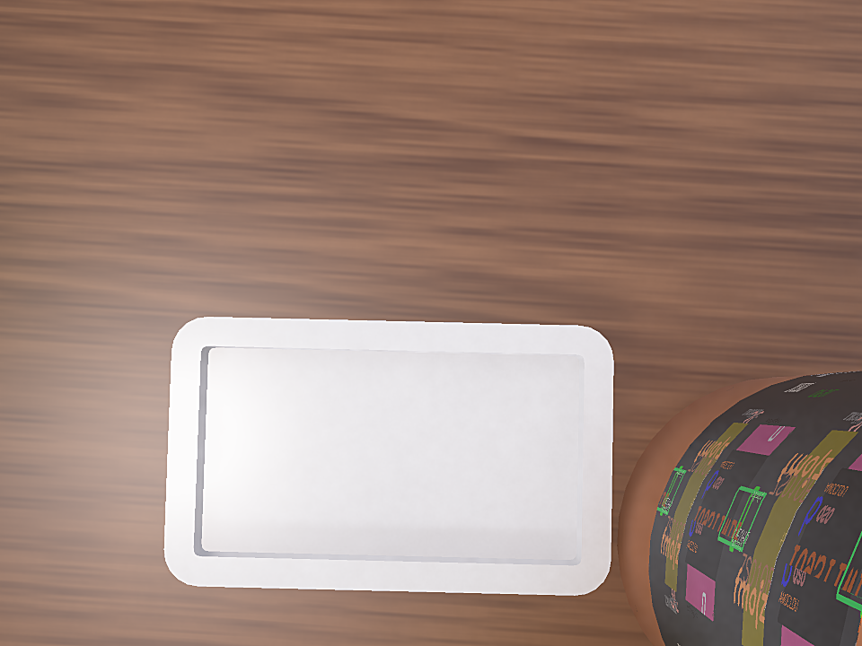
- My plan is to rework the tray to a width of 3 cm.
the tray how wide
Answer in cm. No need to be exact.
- ~6 cm.
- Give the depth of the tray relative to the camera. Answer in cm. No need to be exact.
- ~27 cm.
